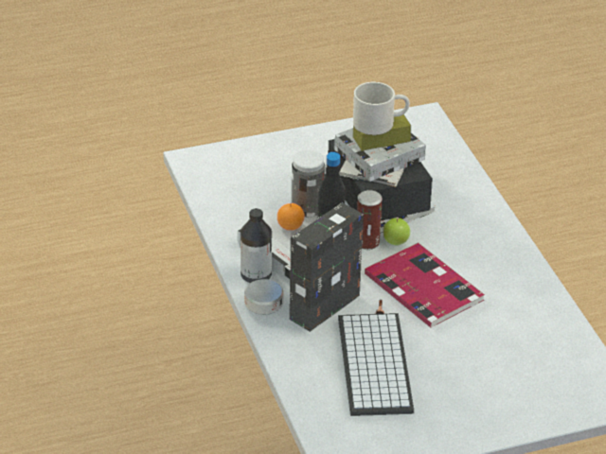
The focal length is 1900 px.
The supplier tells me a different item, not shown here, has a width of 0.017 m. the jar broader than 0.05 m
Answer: yes
